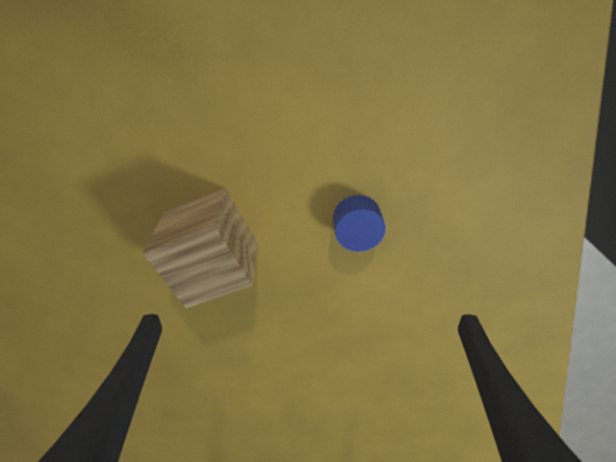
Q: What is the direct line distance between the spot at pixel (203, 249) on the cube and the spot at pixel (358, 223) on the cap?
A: Roughly 3.4 inches.
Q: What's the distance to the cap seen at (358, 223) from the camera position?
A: Roughly 9.3 inches.
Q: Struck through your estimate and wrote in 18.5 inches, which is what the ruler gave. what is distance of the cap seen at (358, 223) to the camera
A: 18.5 inches.
